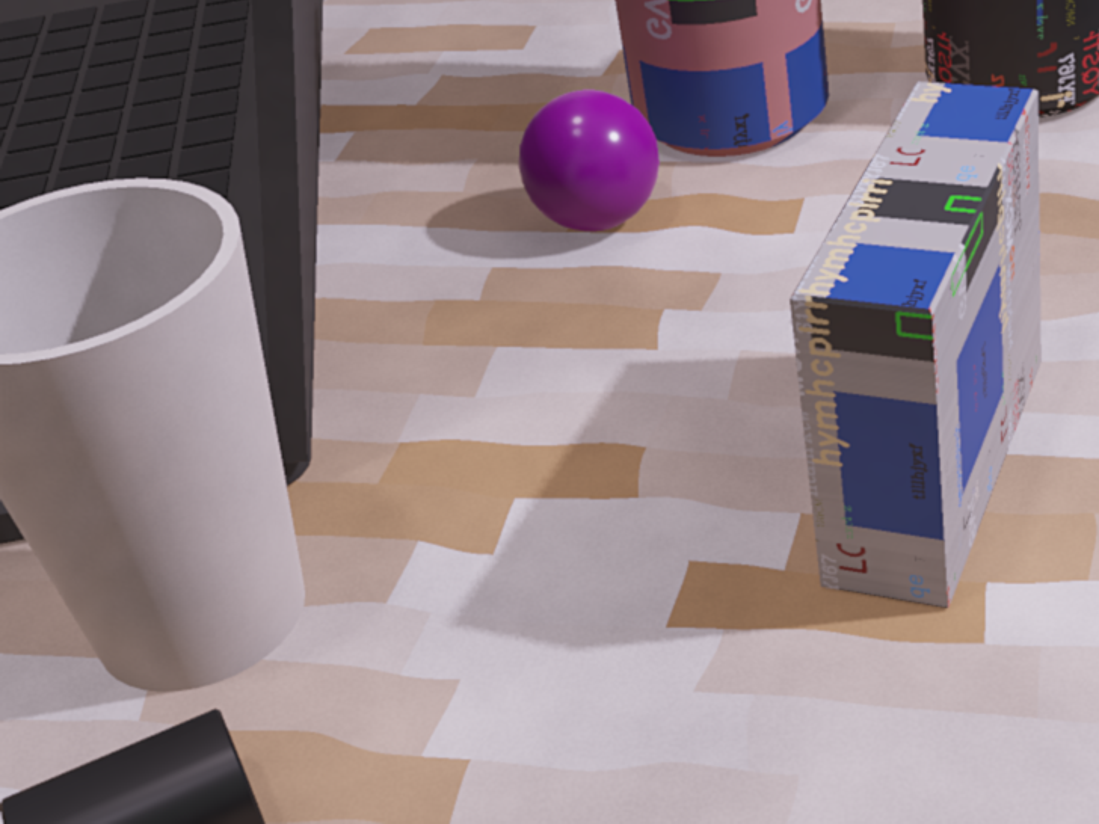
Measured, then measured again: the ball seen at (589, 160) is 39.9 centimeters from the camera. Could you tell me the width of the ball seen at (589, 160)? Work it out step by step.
Distance from the camera = 39.9 cm (as stated)
Edges: (522, 138), (654, 182)
Size in pixels = √((654 − 522)² + (182 − 138)²) = 139 px
Focal length ≈ 1790 px
True size = distance from the camera × size in pixels / focal length = 39.9 × 139 / 1790 = 3.1 cm
